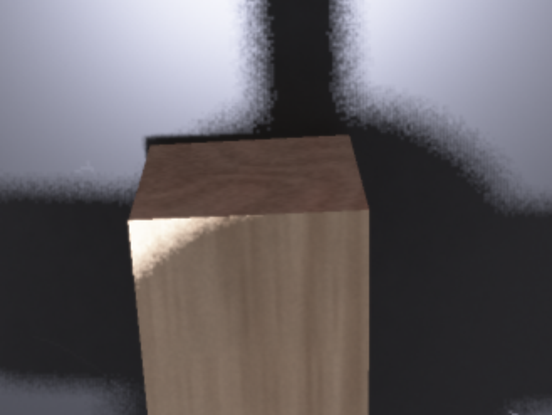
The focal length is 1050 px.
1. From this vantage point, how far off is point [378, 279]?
8.3 inches.
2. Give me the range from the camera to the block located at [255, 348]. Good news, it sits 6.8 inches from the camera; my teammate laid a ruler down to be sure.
6.8 inches.
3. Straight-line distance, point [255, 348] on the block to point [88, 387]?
2.4 inches.
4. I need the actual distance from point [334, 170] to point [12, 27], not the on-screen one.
2.5 inches.
